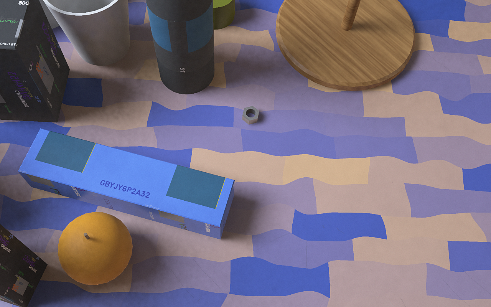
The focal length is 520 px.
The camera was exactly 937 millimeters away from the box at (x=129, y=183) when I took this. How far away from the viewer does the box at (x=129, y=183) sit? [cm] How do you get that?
Depth = 93.7 cm (from the question)
There's nothing to calculate: the depth is 93.7 cm.
